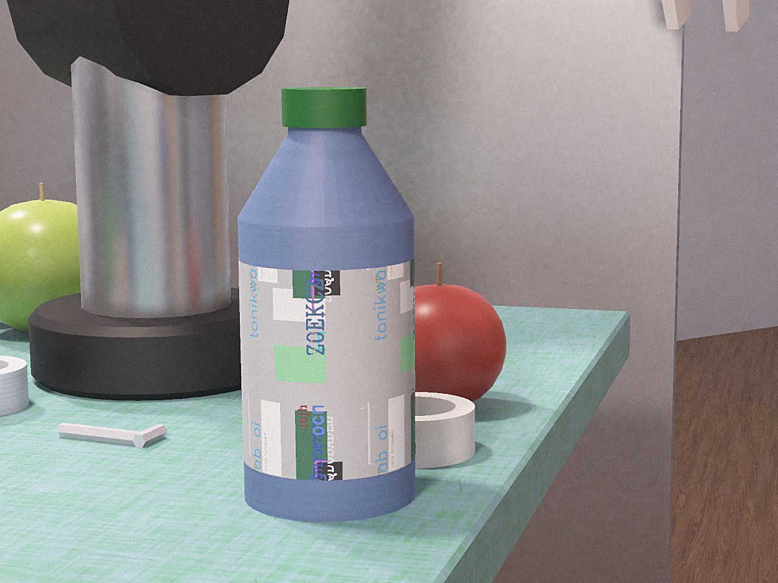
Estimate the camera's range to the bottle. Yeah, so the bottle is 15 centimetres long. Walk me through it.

Real size ≈ 15.0 cm (as stated)
Opposite edges: (324, 87), (330, 521)
Size in the image = sqrt((330 - 324)^2 + (521 - 87)^2) = 434 px
Focal length ≈ 1450 px
Depth = focal length * real size / size in the image = 1450 * 15.0 / 434 = 50.1 cm
